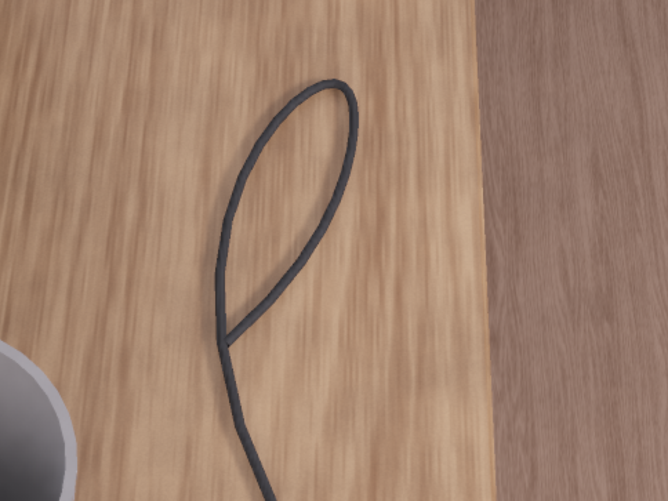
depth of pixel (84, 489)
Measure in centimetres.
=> about 56.3 cm
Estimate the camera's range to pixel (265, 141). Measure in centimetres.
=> about 64.6 cm
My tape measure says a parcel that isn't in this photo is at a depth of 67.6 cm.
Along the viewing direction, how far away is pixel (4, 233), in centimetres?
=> about 62 cm
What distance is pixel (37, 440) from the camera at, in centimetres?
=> about 48.4 cm
